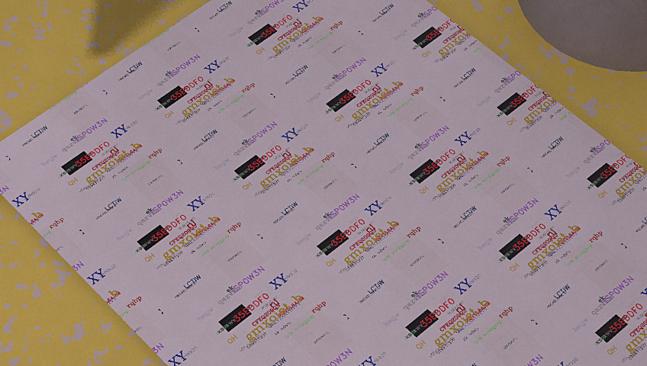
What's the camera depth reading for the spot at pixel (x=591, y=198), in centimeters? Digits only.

67.6

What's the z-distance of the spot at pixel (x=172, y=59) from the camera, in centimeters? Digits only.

72.8

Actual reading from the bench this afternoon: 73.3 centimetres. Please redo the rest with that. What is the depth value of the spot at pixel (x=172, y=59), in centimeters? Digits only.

73.3

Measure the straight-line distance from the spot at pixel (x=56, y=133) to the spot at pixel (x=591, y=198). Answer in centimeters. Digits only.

23.7

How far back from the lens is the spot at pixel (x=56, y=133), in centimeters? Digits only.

71

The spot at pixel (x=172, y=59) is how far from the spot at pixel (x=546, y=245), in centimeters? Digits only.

19.4

